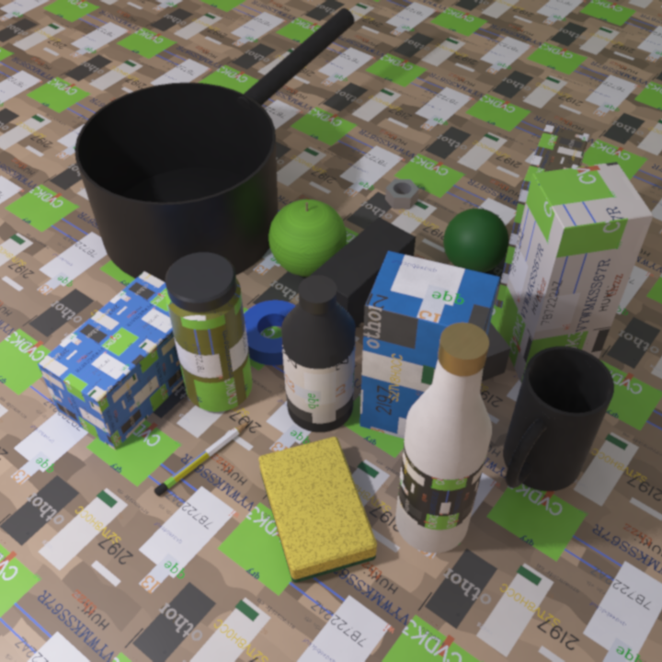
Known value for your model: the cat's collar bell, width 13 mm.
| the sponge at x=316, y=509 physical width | 71 mm |
